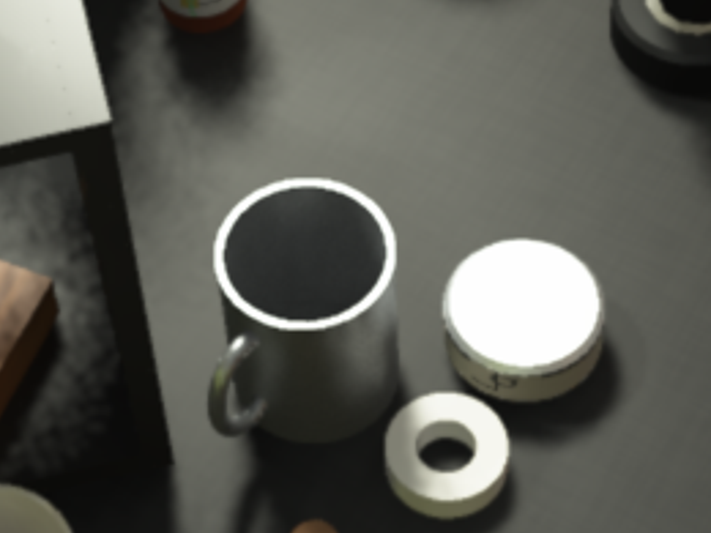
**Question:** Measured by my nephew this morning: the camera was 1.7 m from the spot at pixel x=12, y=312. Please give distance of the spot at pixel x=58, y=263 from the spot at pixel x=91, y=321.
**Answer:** roughly 0.05 m

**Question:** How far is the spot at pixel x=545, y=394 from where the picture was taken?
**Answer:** roughly 1.71 m

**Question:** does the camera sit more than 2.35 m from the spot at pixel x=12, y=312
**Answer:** no

